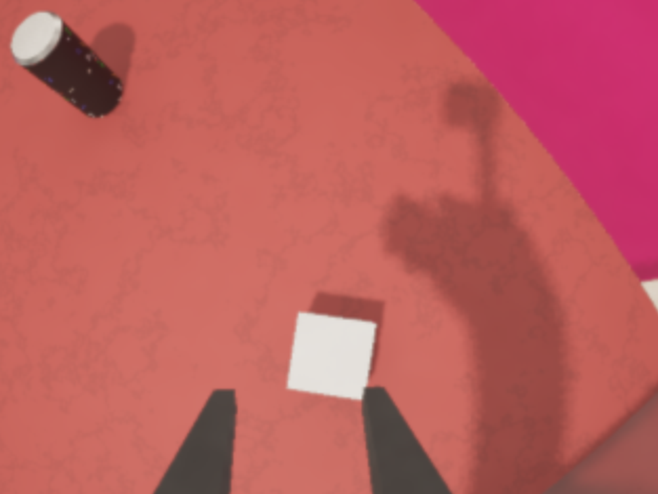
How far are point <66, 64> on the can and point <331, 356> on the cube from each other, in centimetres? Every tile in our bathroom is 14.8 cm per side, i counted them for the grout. Approximately 32.4 cm.
